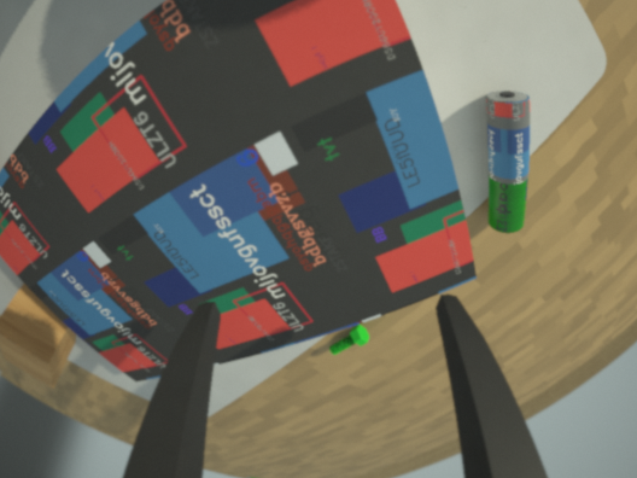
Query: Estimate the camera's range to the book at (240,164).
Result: 4.3 in
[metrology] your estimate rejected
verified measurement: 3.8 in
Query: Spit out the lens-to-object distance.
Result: 3.8 in
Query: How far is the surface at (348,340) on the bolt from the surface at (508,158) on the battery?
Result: 5.3 in
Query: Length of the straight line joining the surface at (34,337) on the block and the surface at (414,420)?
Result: 13.7 in
